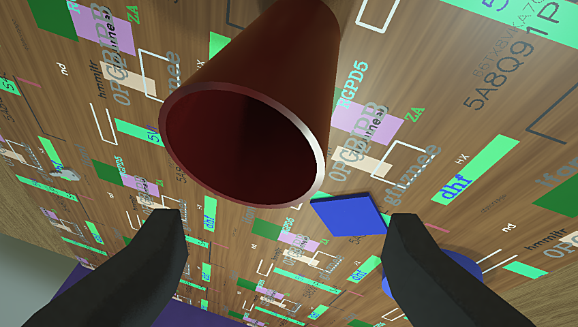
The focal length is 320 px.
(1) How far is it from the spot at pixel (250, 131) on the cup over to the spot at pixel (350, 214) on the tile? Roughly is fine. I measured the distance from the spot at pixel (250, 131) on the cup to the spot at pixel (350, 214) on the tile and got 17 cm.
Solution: 17 cm
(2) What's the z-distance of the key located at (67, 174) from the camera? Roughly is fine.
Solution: Approximately 40 cm
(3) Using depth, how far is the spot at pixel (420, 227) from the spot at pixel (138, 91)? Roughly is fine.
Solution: Approximately 25 cm
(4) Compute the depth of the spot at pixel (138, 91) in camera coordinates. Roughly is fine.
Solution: Approximately 27 cm
